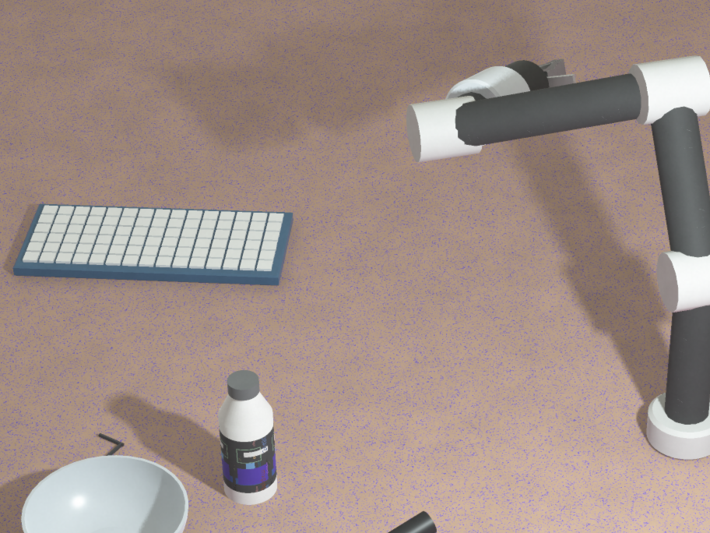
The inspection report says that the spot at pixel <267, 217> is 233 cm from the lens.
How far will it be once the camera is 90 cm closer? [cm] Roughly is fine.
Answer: 143 cm.
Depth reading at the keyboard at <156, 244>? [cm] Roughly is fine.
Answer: About 229 cm.
